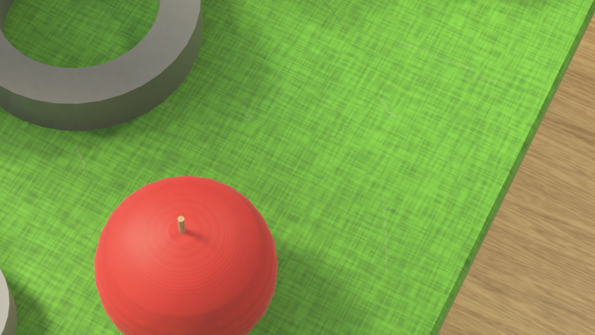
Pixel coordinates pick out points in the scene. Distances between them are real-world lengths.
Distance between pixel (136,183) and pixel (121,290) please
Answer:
0.092 m.
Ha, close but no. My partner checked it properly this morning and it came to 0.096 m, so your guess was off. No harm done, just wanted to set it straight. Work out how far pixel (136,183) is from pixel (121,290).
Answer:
0.096 m.
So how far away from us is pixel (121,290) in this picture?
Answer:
0.5 m.
